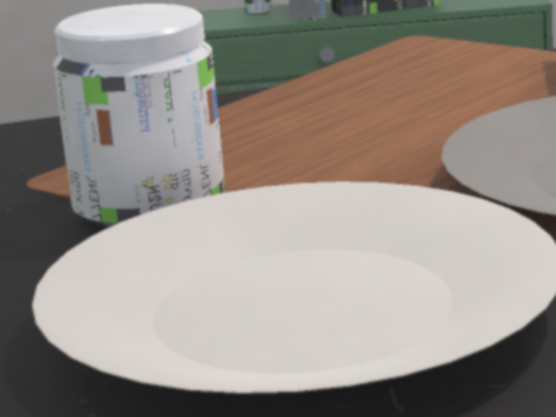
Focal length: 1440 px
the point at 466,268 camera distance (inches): 26.2
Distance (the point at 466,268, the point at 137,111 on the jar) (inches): 7.6
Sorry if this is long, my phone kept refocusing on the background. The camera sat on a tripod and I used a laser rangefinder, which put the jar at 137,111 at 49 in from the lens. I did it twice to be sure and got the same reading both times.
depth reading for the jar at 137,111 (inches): 49
